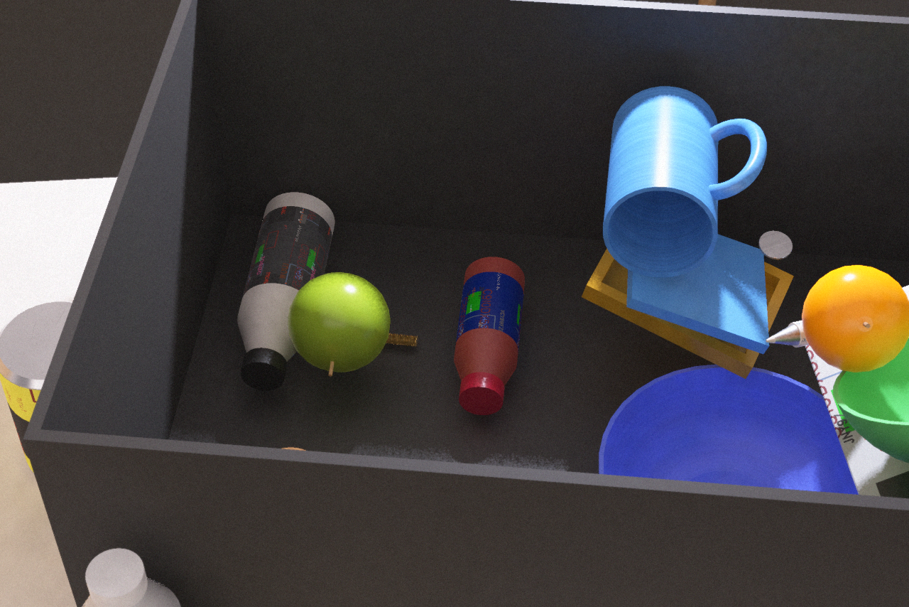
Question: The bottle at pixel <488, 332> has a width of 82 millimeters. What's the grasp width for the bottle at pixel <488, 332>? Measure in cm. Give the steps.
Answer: Real size = 8.2 cm, as given
No estimate is needed, so the answer is 8.2 cm.
